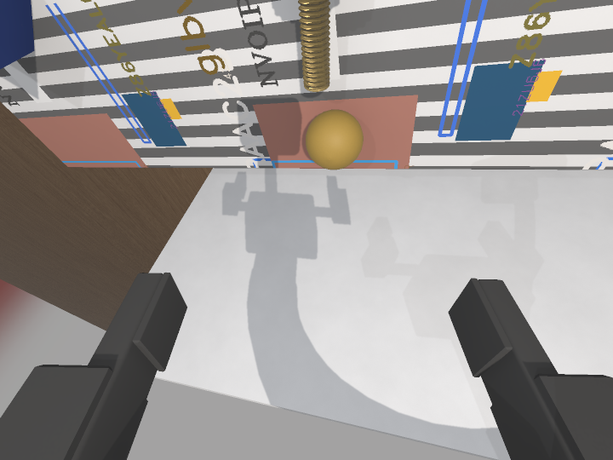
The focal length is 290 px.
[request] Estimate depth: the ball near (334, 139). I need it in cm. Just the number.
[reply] 17.8
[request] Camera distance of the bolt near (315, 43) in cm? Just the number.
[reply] 14.8
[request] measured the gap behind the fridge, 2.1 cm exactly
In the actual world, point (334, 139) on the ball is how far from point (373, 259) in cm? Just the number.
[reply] 25.8
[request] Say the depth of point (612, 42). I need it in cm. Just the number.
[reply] 14.2
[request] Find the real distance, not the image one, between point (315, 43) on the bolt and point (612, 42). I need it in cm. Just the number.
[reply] 14.8
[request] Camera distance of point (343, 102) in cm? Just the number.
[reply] 19.5
